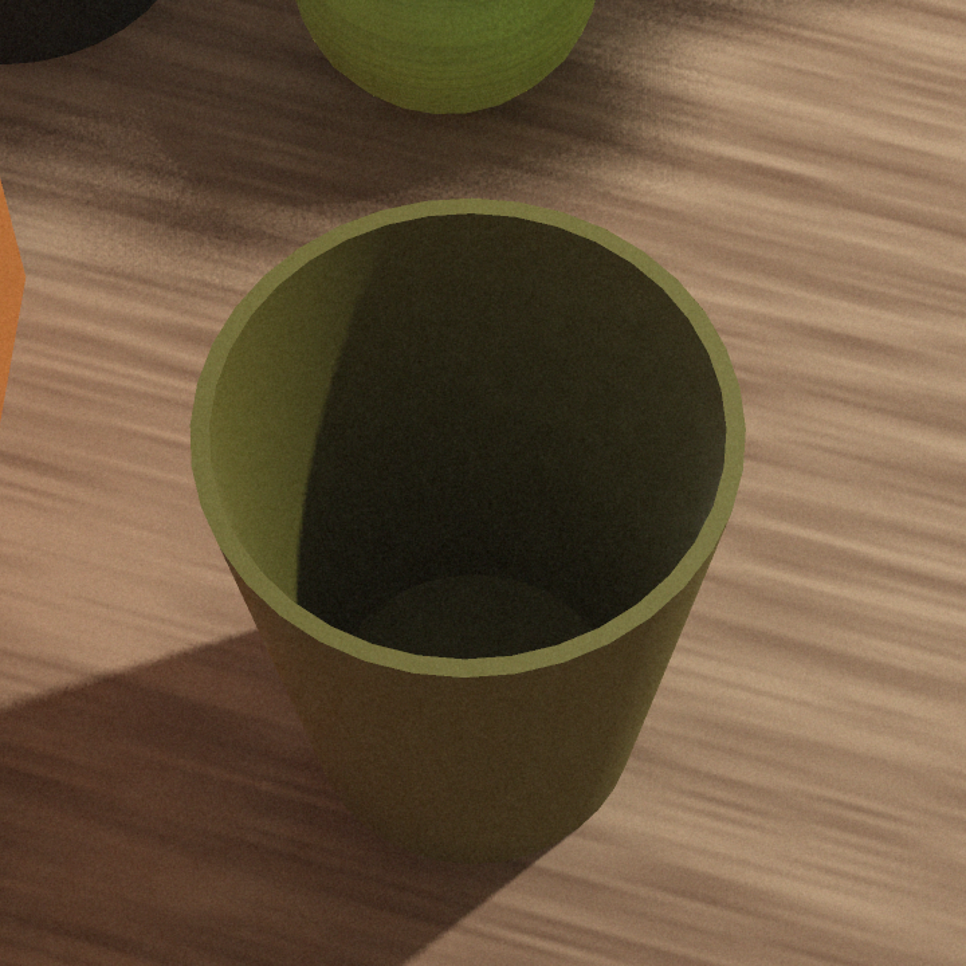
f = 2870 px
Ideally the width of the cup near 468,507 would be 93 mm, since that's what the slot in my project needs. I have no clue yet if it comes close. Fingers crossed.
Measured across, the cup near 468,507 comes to 83 mm.
